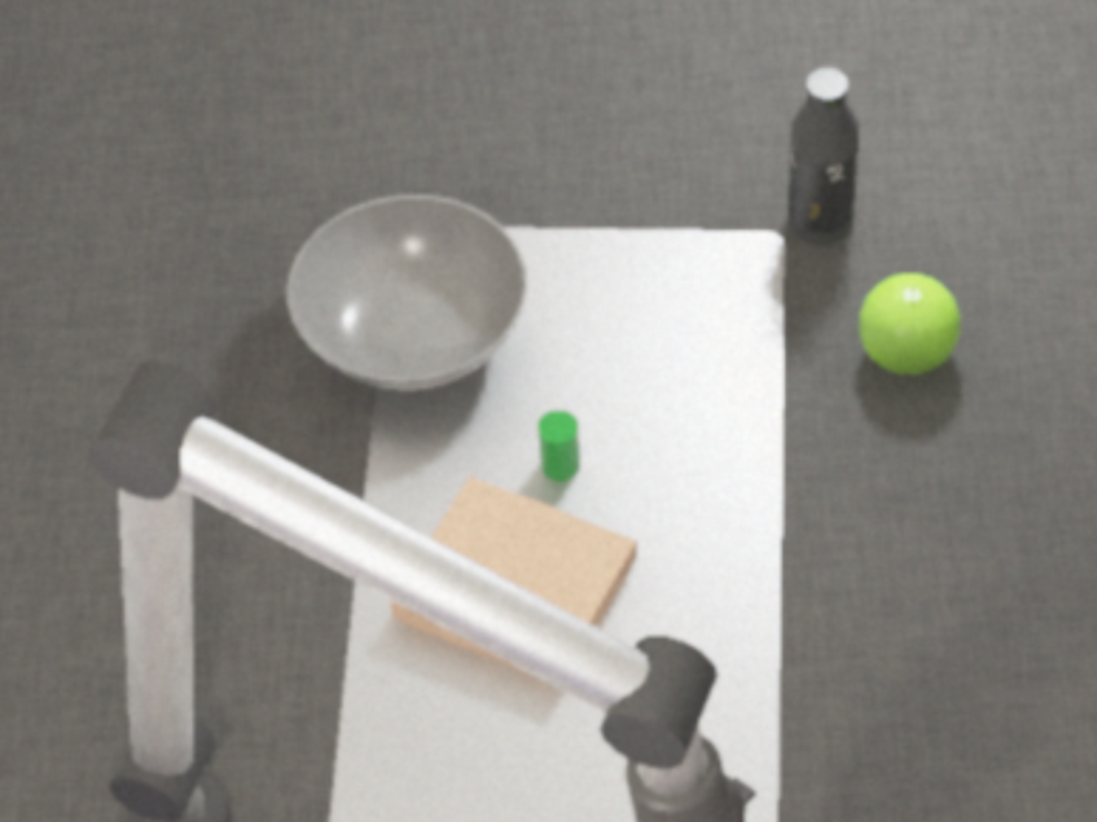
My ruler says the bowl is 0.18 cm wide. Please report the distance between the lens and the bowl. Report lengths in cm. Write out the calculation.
0.18 cm can't be right, so I'll go by the picture.
True size ≈ 18.2 cm
Opposite edges: (290, 291), (525, 291)
Size in the image = 525 - 290 = 235 px
Focal length ≈ 3070 px
Distance from the camera = focal length · true size / size in the image = 3070 · 18.2 / 235 = 237.8 cm
